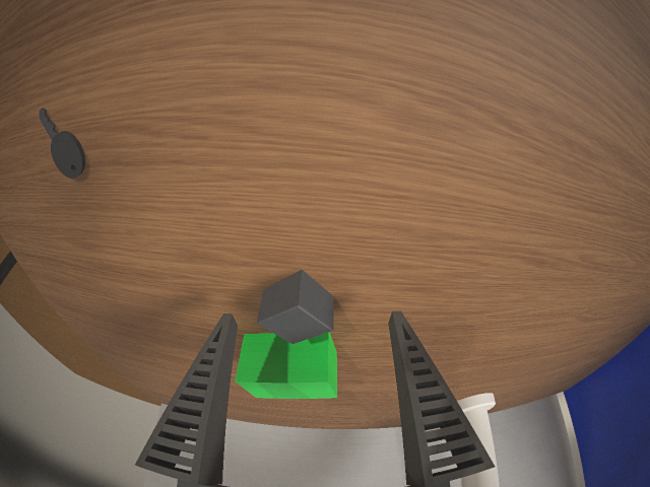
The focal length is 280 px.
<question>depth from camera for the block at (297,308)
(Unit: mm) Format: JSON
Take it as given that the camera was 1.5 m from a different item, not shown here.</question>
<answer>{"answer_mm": 128}</answer>
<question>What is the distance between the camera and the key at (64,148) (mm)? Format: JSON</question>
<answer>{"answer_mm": 89}</answer>
